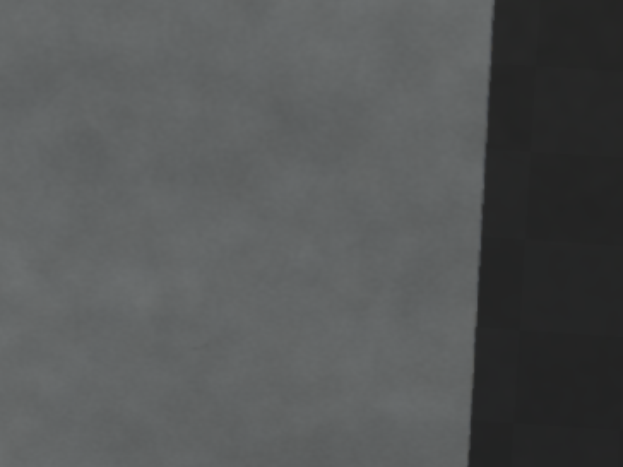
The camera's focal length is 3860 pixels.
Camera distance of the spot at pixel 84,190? about 51.1 cm
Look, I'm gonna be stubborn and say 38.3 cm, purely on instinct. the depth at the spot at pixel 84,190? about 51.1 cm
